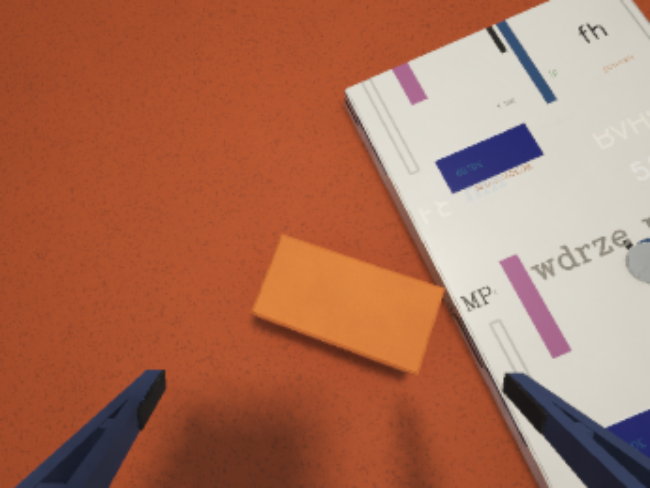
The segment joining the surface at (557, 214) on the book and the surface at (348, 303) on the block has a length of 5 in.
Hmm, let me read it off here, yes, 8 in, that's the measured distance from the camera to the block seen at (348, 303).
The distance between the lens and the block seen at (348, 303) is 8 in.
